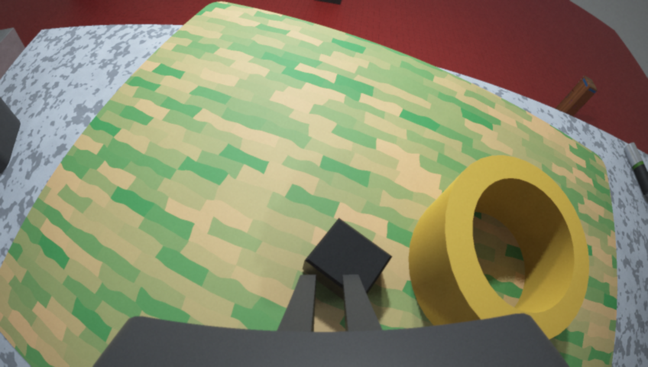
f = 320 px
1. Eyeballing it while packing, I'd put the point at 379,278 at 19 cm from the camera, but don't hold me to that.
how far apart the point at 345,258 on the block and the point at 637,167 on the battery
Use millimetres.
~385 mm
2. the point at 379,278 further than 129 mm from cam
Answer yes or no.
Yes
